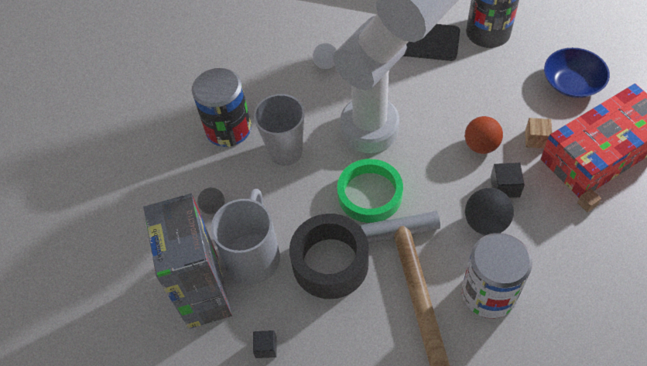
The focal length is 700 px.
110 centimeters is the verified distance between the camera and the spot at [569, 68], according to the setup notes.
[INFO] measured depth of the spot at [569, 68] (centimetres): 110
